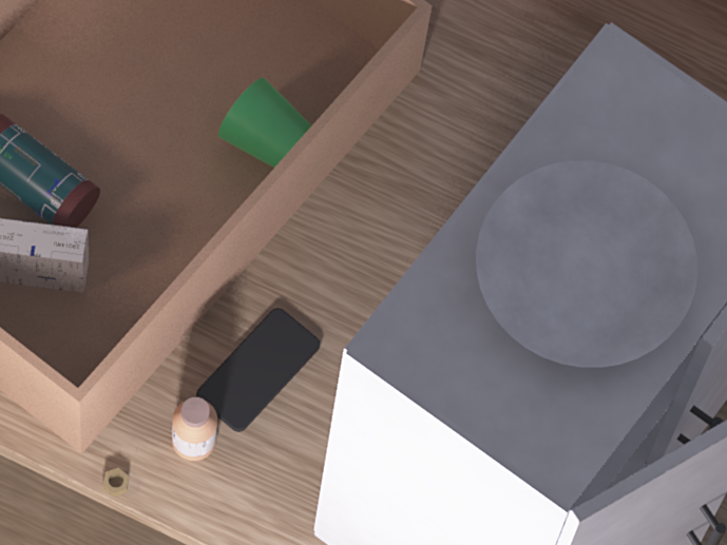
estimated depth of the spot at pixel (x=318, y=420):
3.8 m
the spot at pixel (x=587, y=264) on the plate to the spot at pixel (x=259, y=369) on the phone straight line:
0.65 m
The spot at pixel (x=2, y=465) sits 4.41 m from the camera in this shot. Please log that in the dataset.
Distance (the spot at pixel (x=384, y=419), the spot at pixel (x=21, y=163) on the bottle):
0.7 m
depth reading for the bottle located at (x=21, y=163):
3.81 m
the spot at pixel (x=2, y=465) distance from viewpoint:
4.41 m
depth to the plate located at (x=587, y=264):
3.26 m
